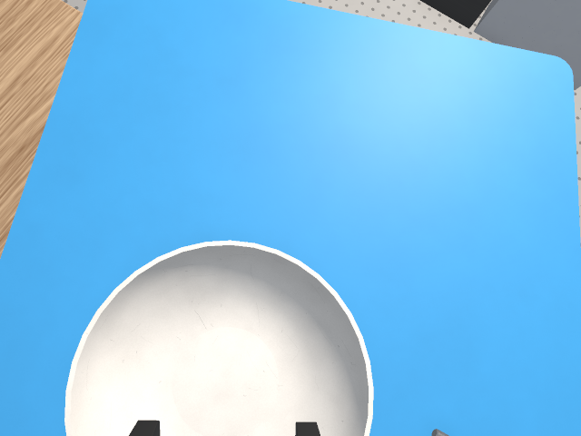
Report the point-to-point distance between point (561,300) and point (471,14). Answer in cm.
142.3 centimetres
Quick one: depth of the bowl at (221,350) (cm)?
28.8 centimetres
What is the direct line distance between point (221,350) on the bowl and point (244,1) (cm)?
29.2 centimetres
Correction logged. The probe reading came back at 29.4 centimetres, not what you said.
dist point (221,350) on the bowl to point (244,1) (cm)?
29.4 centimetres
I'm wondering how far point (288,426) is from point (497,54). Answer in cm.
36.4 centimetres
